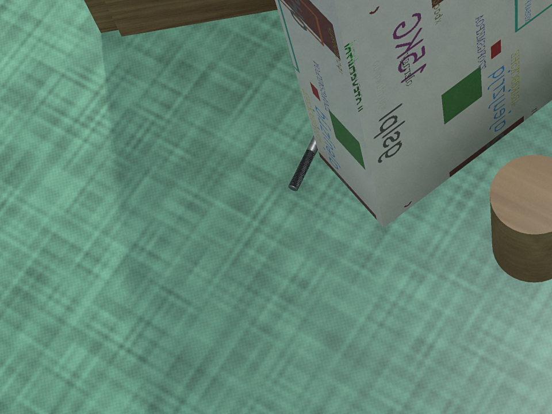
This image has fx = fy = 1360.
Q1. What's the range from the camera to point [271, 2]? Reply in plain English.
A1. That's 21.3in.

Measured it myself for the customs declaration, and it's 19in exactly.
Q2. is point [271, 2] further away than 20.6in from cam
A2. no

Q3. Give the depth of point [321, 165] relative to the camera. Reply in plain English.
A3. That's 18in.

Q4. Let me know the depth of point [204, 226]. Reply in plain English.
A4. The camera is 17.9in from point [204, 226].

